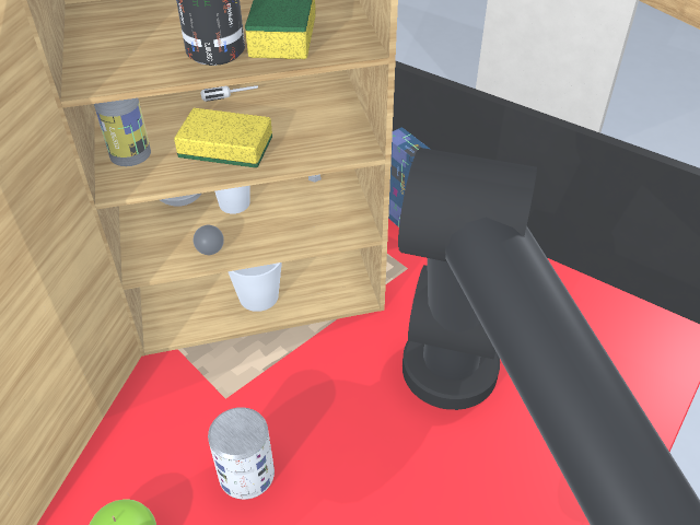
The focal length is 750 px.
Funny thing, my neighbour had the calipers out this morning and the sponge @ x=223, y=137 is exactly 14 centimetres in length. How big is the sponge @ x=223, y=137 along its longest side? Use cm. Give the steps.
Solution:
Actual size ≈ 14.0 cm (as stated)
There's nothing to calculate: the length is 14.0 cm.
